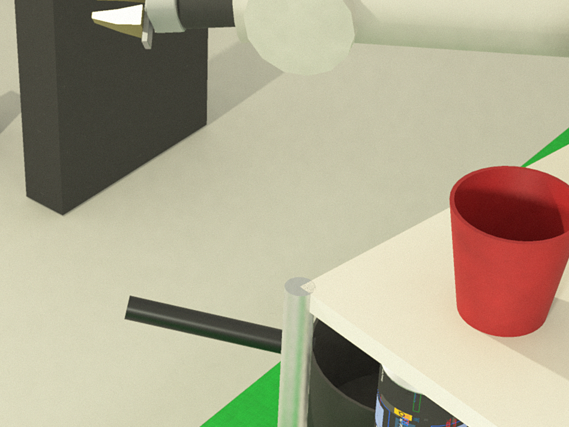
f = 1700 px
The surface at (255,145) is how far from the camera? Around 123.2in.
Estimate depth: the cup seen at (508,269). Around 42.3in.
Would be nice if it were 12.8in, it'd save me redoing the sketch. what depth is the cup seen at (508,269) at Around 42.3in.
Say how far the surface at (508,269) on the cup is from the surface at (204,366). Around 62.3in.
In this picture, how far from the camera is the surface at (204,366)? Around 103.2in.
